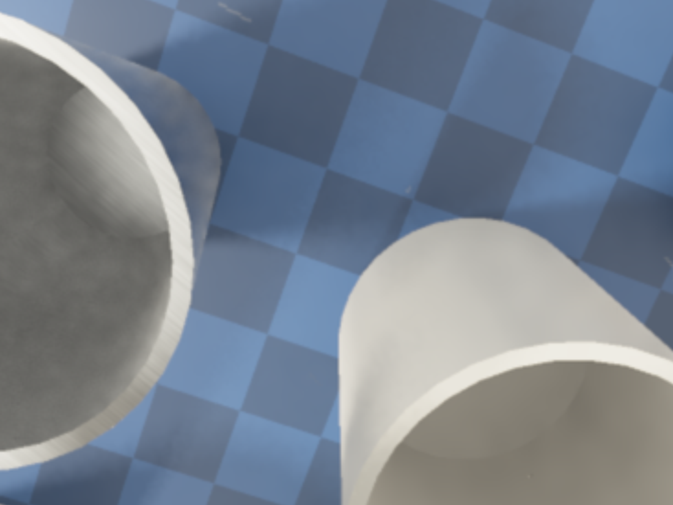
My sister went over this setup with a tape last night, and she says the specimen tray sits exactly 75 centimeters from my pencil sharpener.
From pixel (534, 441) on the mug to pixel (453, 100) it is 10 centimeters.
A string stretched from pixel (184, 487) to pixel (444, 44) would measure 15 centimeters.
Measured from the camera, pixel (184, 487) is 25 centimeters away.
